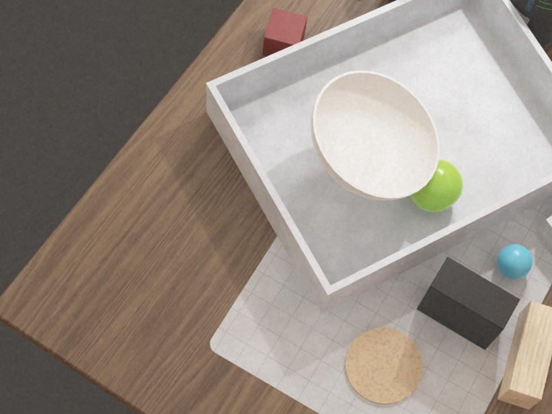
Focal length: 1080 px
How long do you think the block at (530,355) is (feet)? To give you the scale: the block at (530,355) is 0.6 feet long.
No need to estimate: it's 0.6 feet.
